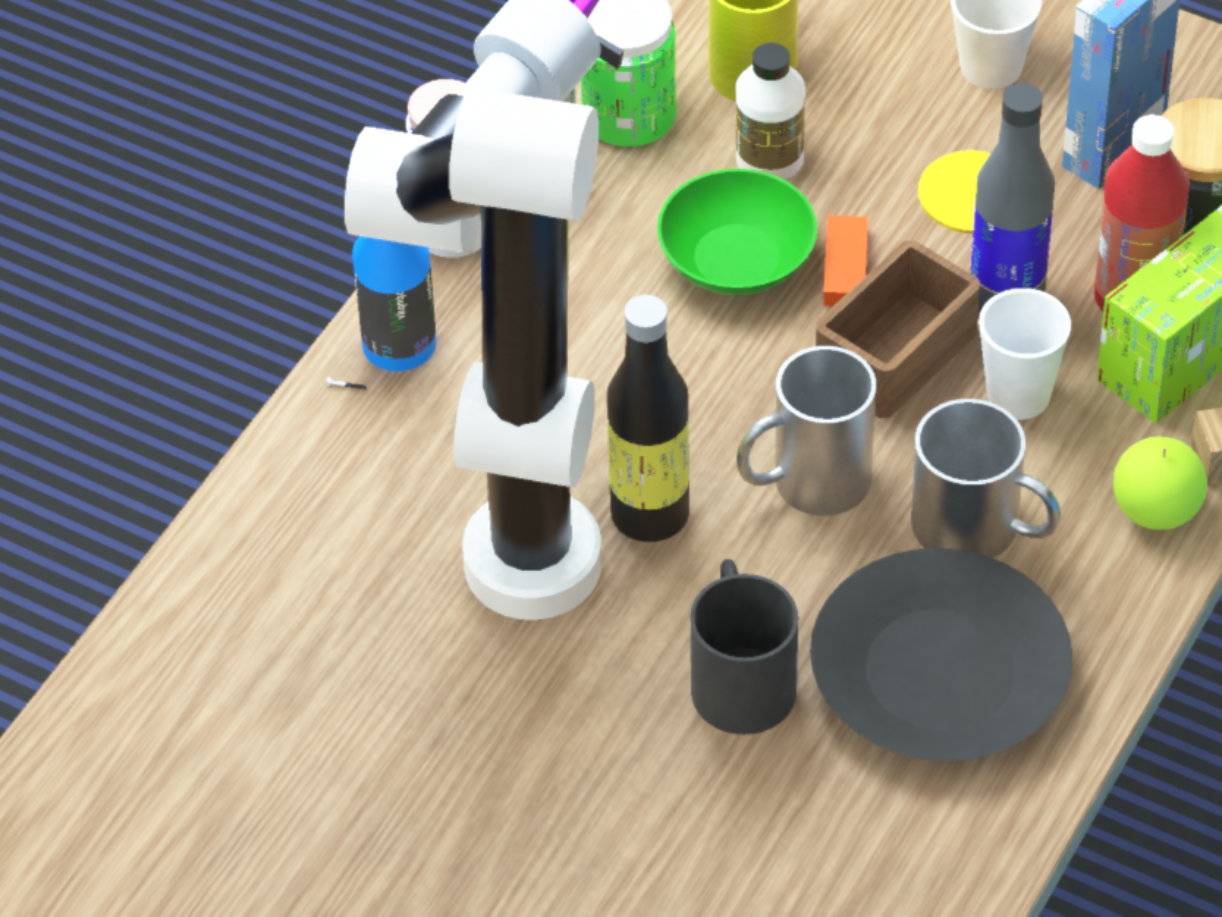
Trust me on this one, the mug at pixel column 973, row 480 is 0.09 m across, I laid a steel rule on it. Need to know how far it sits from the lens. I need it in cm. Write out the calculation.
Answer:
Actual span ≈ 9.0 cm, as given
Opposite edges: (914, 474), (1040, 481)
Span in pixels = √((1040 − 914)² + (481 − 474)²) = 126 px
Focal length ≈ 4030 px
Depth = focal length × actual span / span in pixels = 4030 × 9.0 / 126 = 287.9 cm
